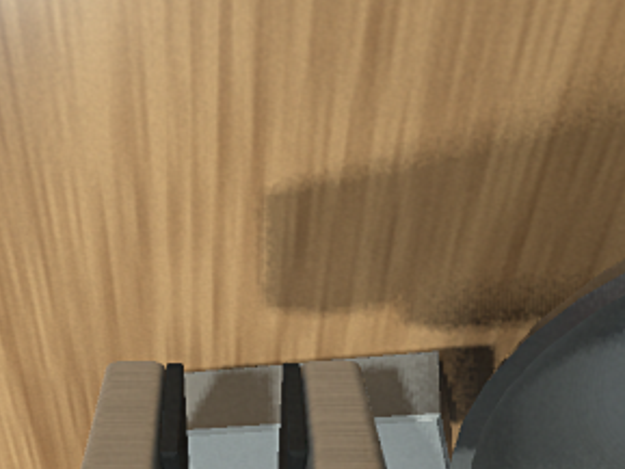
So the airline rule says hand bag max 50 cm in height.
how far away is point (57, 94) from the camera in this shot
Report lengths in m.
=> 0.124 metres
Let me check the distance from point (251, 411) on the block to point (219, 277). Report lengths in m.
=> 0.024 metres
